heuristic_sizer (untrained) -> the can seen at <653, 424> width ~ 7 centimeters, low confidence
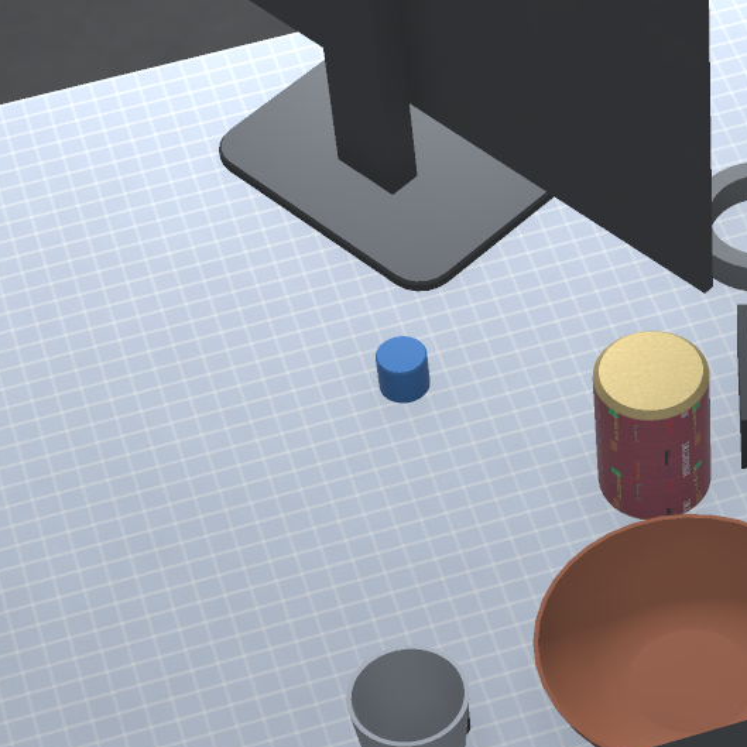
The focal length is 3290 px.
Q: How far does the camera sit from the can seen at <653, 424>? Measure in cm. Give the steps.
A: Real size ≈ 7.1 cm
Edge pixels: (596, 425), (709, 424)
Size in the image = sqrt((709 - 596)^2 + (425 - 424)^2) = 113 px
Distance = focal length * real size / size in the image = 3290 * 7.1 / 113 = 206.7 cm
